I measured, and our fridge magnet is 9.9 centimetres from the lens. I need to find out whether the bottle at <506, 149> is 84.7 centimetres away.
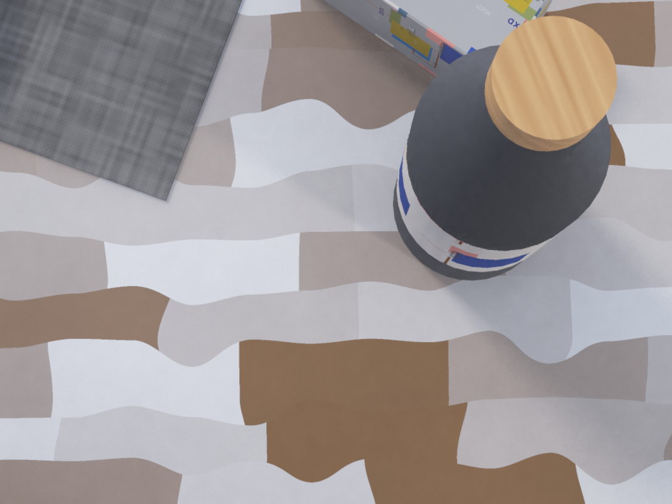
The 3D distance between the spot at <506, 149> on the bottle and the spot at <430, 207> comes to 7.2 centimetres.
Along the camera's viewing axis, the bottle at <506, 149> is 39.9 centimetres out.
